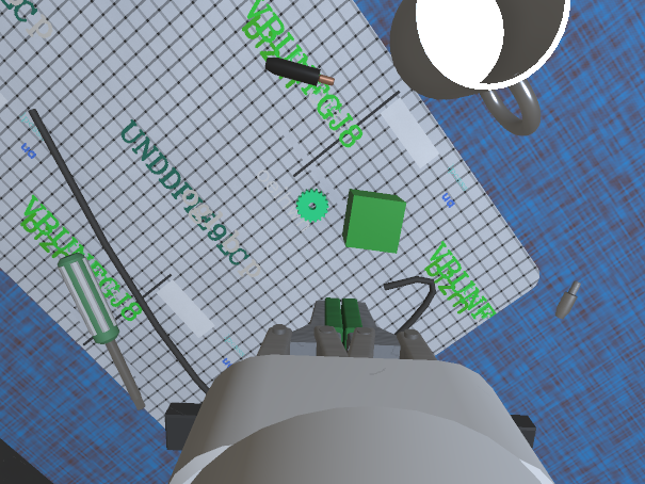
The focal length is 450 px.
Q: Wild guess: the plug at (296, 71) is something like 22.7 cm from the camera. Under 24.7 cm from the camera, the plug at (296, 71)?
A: No
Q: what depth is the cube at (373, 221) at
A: The camera is 30.5 cm from the cube at (373, 221).
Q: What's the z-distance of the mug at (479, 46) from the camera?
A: 31 cm or so.
